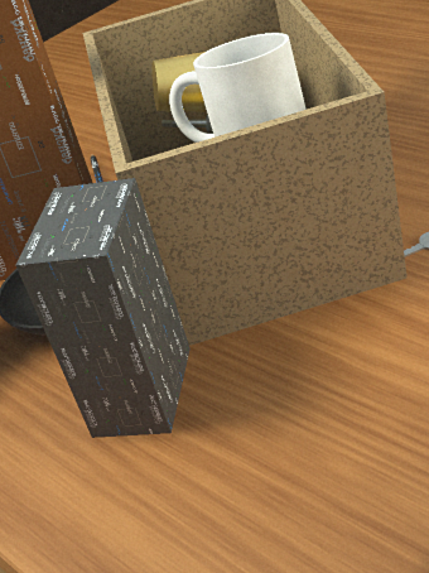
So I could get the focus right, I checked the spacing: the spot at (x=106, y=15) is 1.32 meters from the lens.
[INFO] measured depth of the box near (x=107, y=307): 0.552 meters.
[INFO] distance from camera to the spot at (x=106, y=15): 1.32 meters.
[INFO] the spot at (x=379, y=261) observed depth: 0.678 meters.
